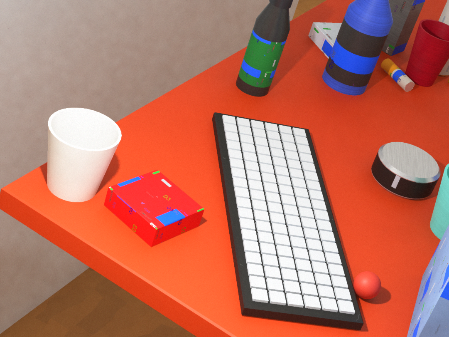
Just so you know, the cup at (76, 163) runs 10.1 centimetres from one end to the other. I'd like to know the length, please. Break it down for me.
Actual span ≈ 10.1 cm (from the question)
No estimate is needed, so the answer is 10.1 cm.
